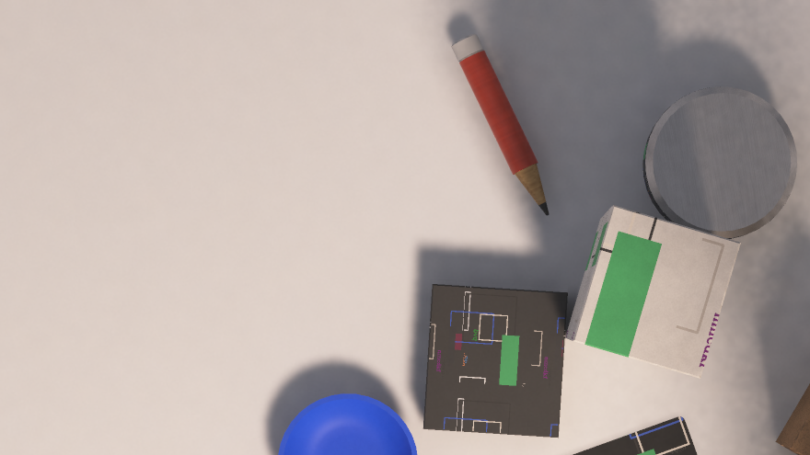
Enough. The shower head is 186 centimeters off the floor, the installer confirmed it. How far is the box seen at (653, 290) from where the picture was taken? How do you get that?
Physical size: about 7.0 cm
Edge pixels: (585, 270), (720, 310)
Size in the image = sqrt((720 - 585)^2 + (310 - 270)^2) = 141 px
Focal length: about 2500 px
Depth = focal length * physical size / size in the image = 2500 * 7.0 / 141 = 124.1 cm
